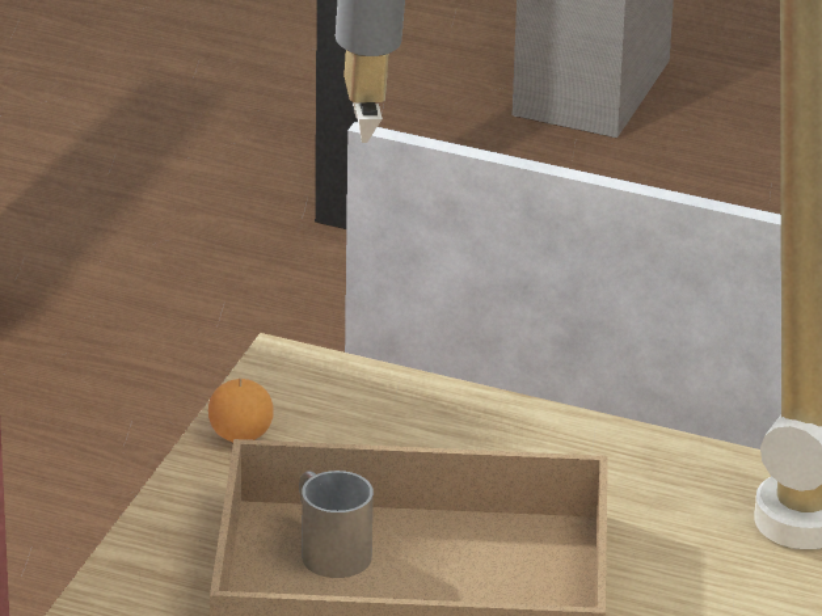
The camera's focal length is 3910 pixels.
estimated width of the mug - 7 centimeters
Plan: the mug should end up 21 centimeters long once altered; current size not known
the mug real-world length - 11 centimeters
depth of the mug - 386 centimeters
